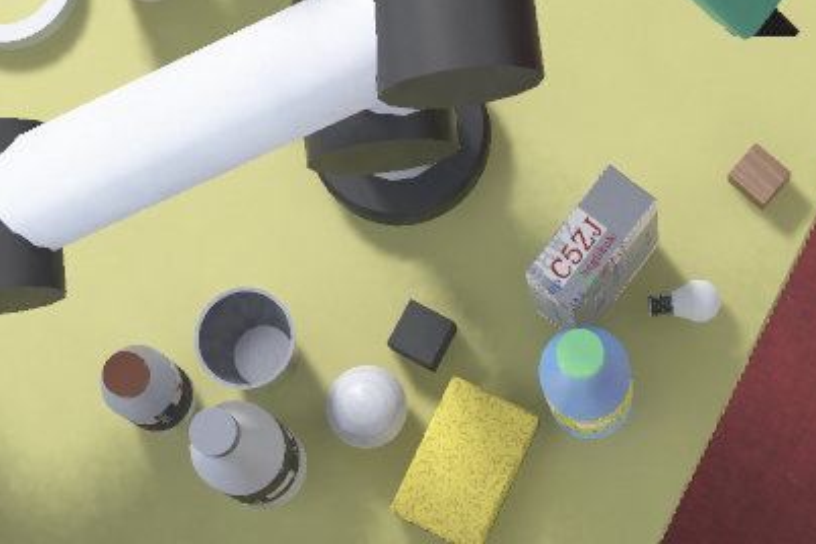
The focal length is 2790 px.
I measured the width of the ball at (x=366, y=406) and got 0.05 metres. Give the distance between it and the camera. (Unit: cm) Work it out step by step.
Actual size ~ 5.0 cm (given)
Edges: (327, 406), (406, 406)
Size in pixels = 406 - 327 = 79 px
Depth = focal length * actual size / size in pixels = 2790 * 5.0 / 79 = 176.6 cm
